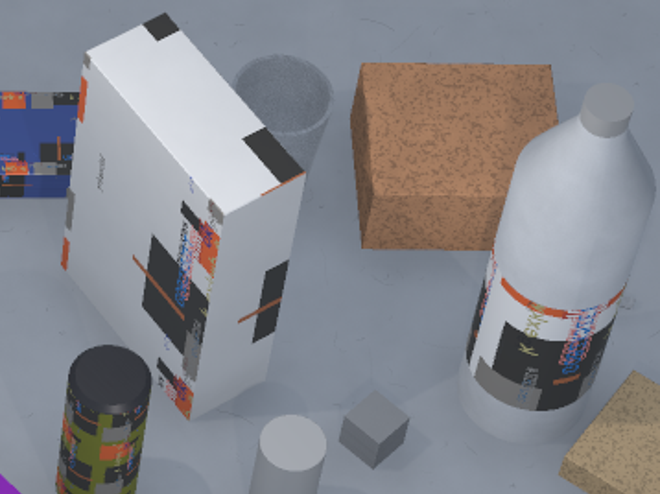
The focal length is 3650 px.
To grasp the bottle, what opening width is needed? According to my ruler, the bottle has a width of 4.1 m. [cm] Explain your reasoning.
4.1 m can't be right, so I'll go by the picture.
Distance from the camera ≈ 230.9 cm
Opposite edges: (494, 240), (626, 283)
Size in pixels = √((626 − 494)² + (283 − 240)²) = 139 px
Physical size = distance from the camera × size in pixels ÷ focal length = 230.9 × 139 ÷ 3650 = 8.8 cm
